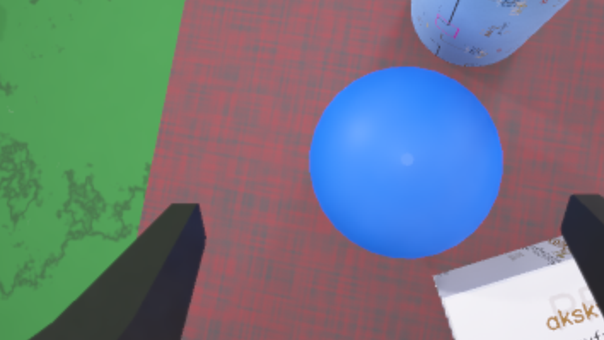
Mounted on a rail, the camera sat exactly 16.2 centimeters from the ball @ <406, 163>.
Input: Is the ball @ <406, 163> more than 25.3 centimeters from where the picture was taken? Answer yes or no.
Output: No
